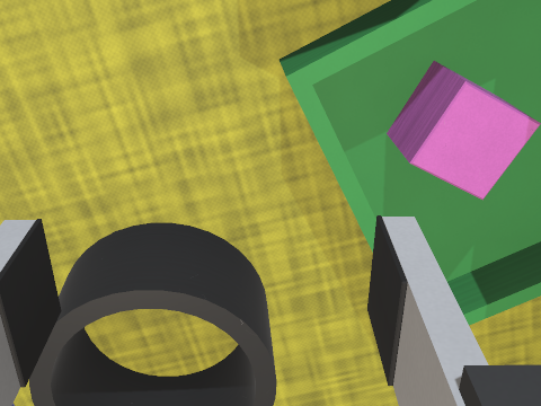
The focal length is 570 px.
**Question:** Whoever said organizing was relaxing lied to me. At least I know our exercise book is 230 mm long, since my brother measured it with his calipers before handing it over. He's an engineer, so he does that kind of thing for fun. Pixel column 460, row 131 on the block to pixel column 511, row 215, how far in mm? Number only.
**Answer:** 71

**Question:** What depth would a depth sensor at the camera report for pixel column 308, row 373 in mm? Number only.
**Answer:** 277

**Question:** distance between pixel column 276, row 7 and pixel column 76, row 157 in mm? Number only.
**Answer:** 95

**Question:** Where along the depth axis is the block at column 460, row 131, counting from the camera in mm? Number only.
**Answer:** 189

